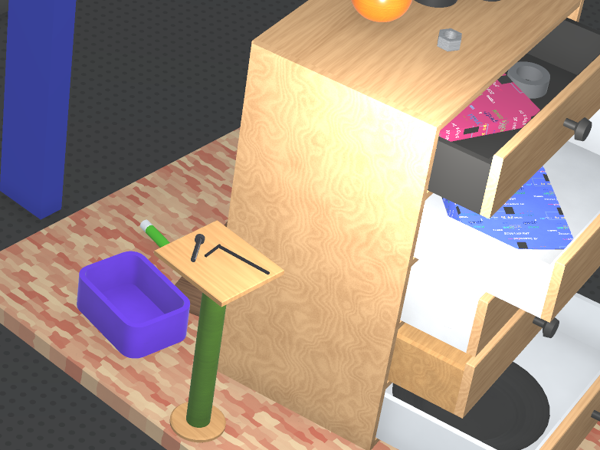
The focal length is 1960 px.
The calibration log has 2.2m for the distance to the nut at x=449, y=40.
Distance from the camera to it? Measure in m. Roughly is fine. 2.2m
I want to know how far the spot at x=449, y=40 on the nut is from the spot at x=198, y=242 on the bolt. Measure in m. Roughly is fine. 0.4m
